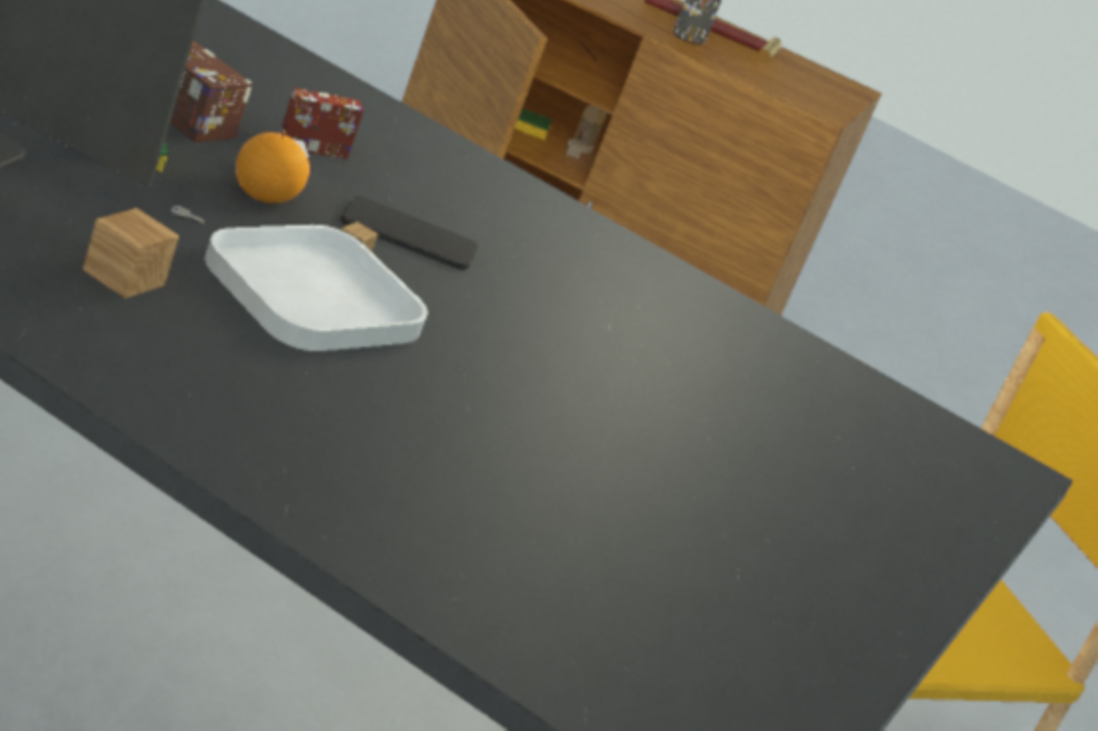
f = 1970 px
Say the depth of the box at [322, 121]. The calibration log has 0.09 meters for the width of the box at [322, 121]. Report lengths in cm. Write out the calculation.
Physical span = 9.0 cm, as given
Edges: (286, 111), (356, 133)
Apparent span = √((356 − 286)² + (133 − 111)²) = 73 px
Distance from the camera = focal length × physical span ÷ apparent span = 1970 × 9.0 ÷ 73 = 242.9 cm
